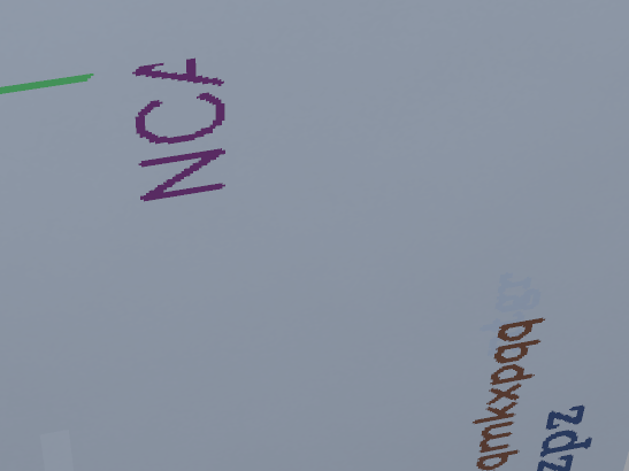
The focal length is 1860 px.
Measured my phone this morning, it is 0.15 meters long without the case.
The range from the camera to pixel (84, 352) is 0.22 meters.
